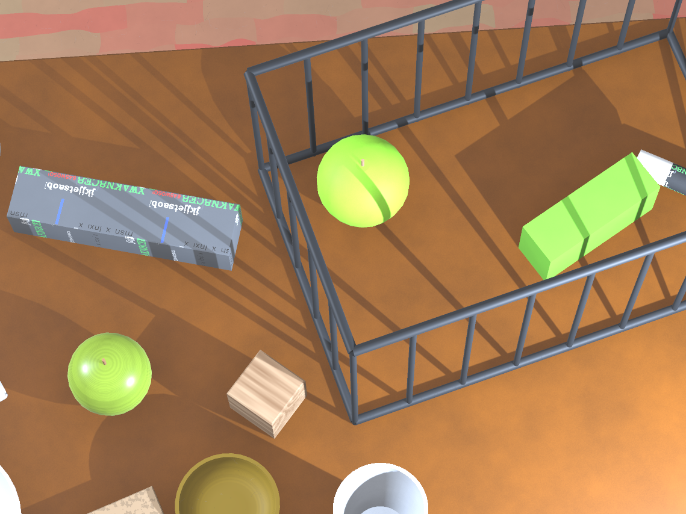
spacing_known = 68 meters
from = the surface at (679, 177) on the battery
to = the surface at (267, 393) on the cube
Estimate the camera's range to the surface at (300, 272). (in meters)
1.65 meters or so.
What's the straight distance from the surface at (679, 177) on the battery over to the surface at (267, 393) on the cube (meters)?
It looks closer to 0.39 meters, so I'd double-check that 68 meters.
